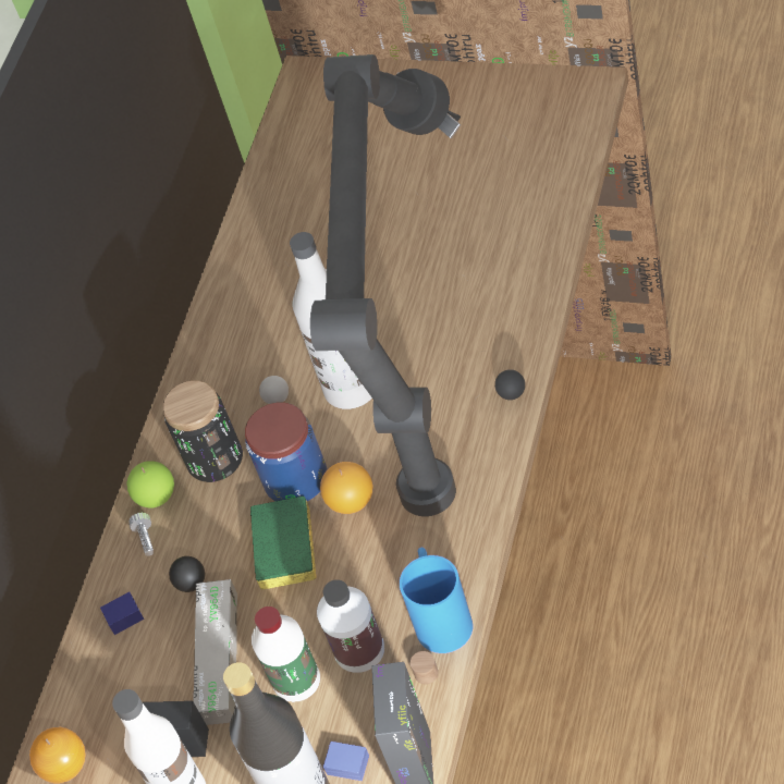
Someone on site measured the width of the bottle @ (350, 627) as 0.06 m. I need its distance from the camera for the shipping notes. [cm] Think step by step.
Actual size = 6.0 cm (from the question)
Opposite edges: (326, 634), (374, 615)
Size in the image = √((374 − 326)² + (634 − 615)²) = 52 px
Focal length ≈ 1920 px
Distance from the camera = focal length × actual size / size in the image = 1920 × 6.0 / 52 = 221.5 cm
